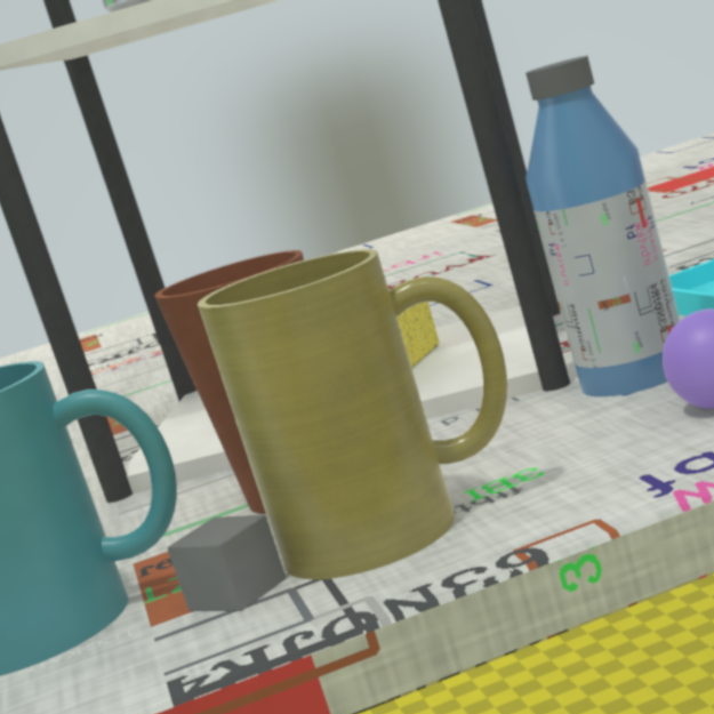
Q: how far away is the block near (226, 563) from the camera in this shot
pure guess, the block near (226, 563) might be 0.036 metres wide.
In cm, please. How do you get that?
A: True size: about 3.8 cm
Endpoints: (179, 580), (275, 548)
Apparent size = sqrt((275 - 179)^2 + (580 - 548)^2) = 101 px
Focal length: about 1500 px
Distance from the camera = focal length * true size / apparent size = 1500 * 3.8 / 101 = 56.4 cm
